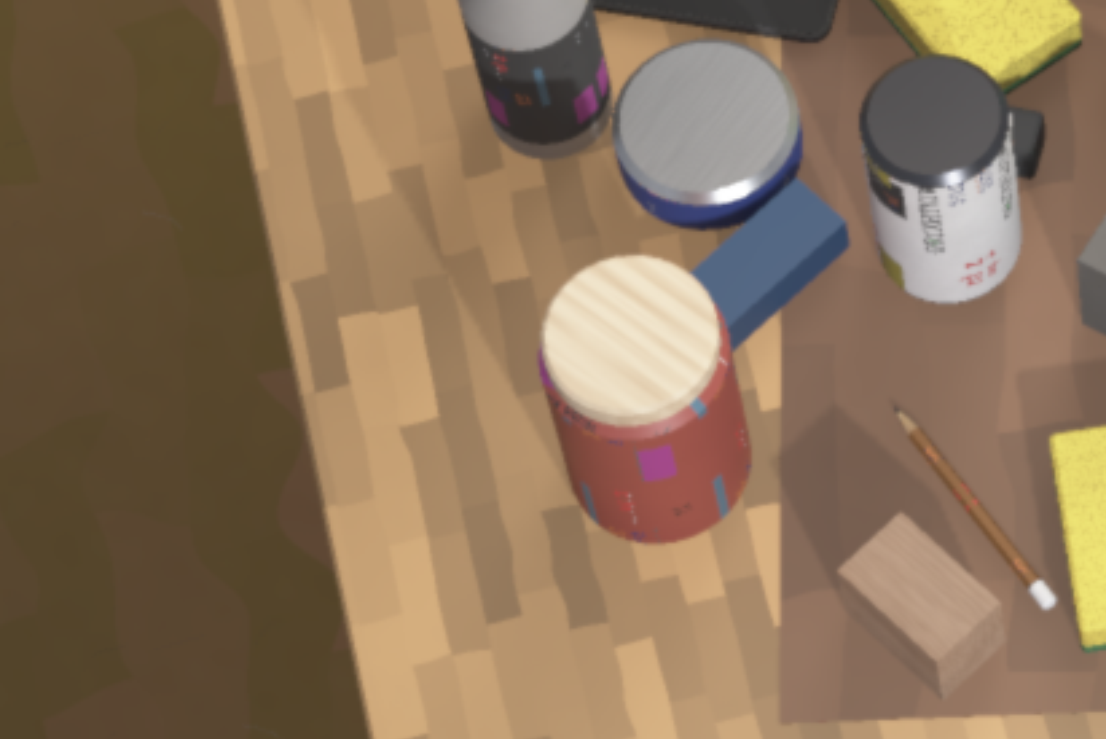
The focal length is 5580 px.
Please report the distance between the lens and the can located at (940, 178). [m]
2.42 meters.
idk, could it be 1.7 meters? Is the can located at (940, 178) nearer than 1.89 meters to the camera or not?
No.
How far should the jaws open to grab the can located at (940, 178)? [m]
0.06 meters.
